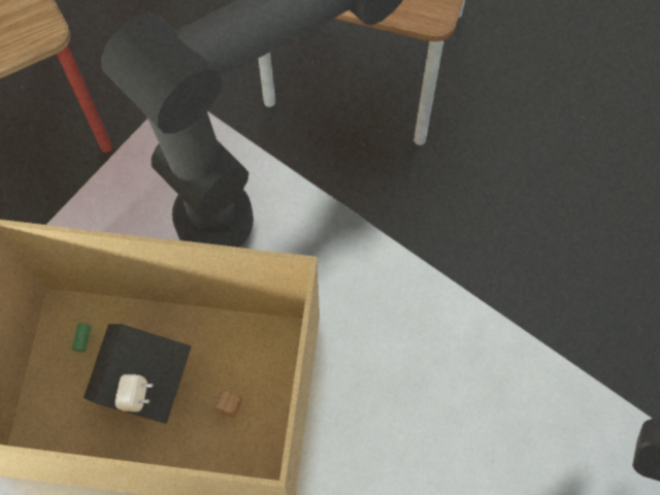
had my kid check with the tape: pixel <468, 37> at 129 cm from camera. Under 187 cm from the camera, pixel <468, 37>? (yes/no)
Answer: yes
